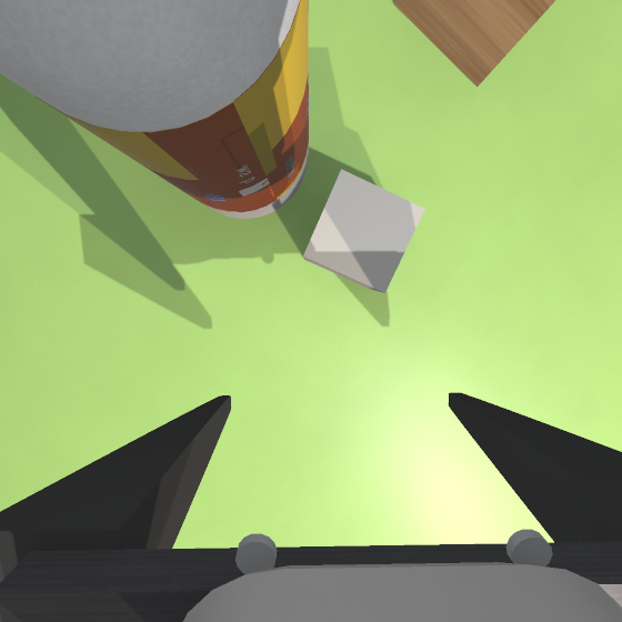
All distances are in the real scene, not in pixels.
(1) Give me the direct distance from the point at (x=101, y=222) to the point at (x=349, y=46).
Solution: It's about 127 millimeters.
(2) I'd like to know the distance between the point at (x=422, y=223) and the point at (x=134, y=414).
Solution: Roughly 156 millimeters in a straight line.
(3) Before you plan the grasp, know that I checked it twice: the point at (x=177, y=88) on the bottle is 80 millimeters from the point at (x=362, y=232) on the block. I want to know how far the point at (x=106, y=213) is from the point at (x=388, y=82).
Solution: I get 143 millimeters.
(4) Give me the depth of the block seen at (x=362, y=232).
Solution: The depth is 117 millimeters.
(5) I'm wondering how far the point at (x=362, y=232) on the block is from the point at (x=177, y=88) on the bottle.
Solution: 80 millimeters, going by the figure you gave.
